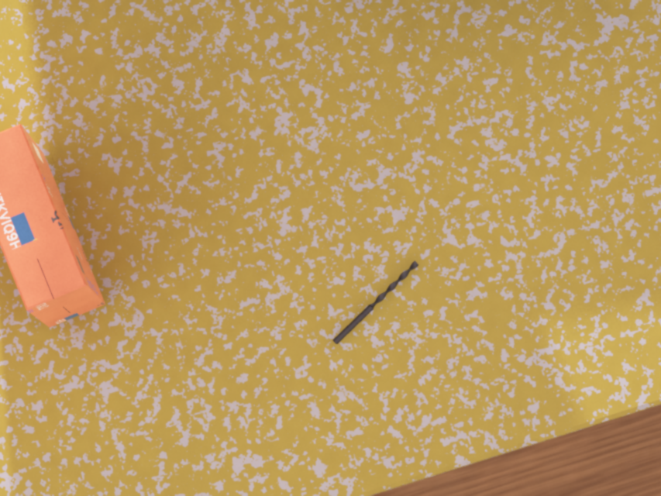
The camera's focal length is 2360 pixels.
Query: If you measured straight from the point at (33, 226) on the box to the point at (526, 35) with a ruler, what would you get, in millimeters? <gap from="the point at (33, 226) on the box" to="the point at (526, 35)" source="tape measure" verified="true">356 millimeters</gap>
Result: 356
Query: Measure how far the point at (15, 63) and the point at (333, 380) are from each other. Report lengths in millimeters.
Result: 294
